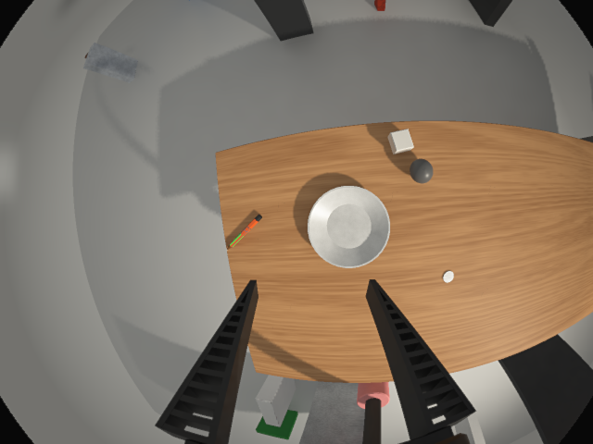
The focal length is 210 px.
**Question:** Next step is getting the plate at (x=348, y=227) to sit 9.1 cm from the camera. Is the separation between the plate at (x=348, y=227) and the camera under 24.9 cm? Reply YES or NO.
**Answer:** NO.

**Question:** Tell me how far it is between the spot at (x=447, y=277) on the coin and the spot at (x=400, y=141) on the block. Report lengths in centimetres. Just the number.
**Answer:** 27.4

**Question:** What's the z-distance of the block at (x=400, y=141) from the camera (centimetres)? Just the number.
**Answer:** 30.7

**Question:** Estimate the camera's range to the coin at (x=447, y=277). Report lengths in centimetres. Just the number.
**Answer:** 33.8

